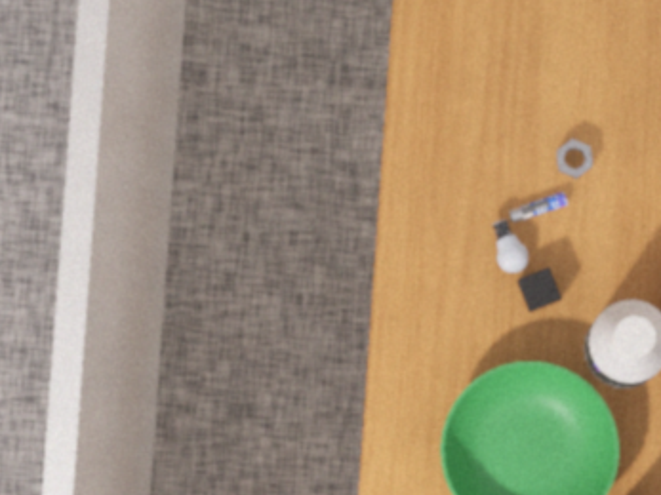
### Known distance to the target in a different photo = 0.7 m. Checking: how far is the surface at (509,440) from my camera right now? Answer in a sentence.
I'd say 3.92 m.

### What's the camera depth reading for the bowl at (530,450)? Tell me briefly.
Looks like 3.92 m.

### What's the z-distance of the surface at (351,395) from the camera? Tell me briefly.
Around 4.8 m.

